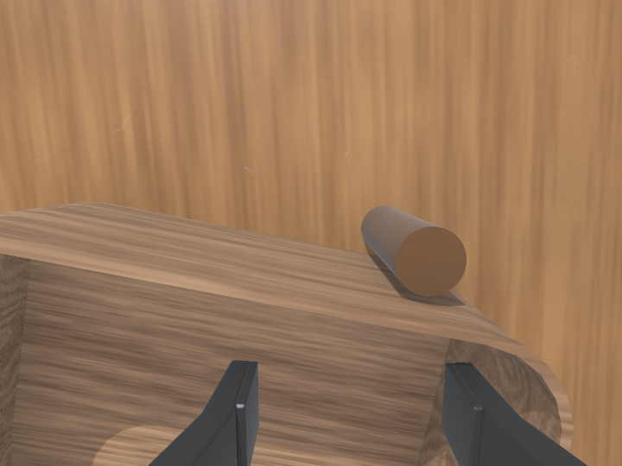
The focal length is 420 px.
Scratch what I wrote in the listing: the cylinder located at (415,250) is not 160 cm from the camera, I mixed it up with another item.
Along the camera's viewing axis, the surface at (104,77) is 16.7 cm out.
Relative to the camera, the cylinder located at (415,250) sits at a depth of 11.2 cm.
